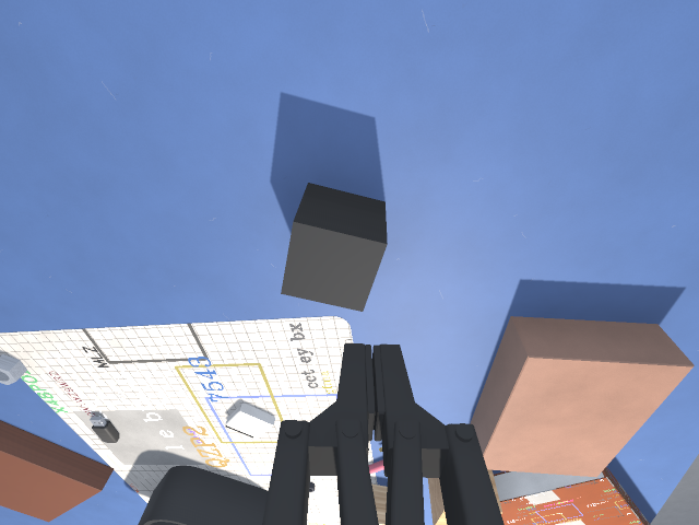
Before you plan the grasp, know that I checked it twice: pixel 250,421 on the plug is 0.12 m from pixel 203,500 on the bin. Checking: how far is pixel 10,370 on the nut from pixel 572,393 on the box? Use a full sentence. Measured in 3D, the distance from pixel 10,370 on the nut to pixel 572,393 on the box is 0.368 m.
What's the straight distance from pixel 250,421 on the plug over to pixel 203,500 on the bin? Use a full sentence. Pixel 250,421 on the plug and pixel 203,500 on the bin are 0.12 m apart.
